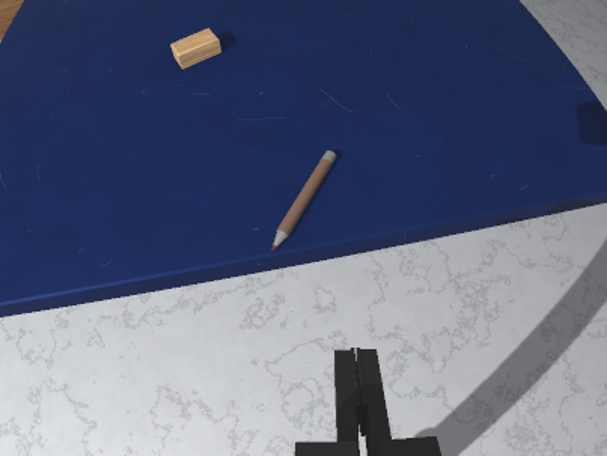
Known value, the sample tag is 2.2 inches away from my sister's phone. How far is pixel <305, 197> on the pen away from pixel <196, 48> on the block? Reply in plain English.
Close to 8.6 inches.
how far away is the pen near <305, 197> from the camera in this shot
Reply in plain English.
Maybe 13 inches.
